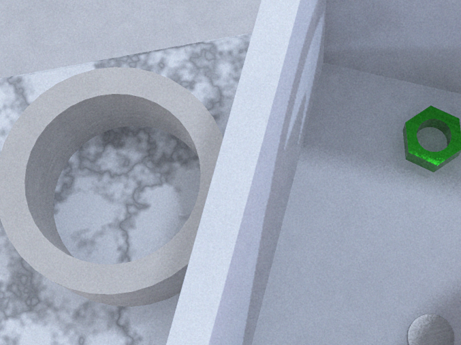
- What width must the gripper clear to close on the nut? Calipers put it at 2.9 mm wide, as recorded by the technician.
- It looks closer to 2.9 centimetres, so I'd double-check that 2.9 mm.
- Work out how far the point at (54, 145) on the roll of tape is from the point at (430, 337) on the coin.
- Around 19.4 centimetres.
